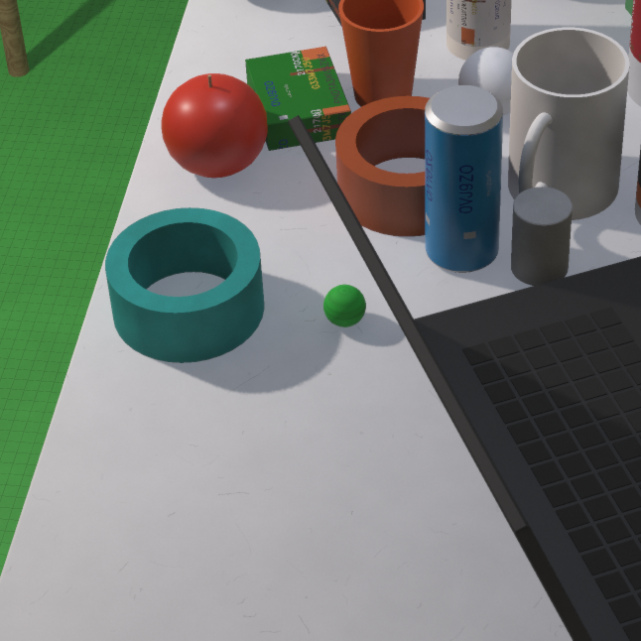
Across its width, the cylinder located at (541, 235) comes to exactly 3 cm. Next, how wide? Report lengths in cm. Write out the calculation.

Actual size = 3.0 cm, as given
There's nothing to calculate: the width is 3.0 cm.
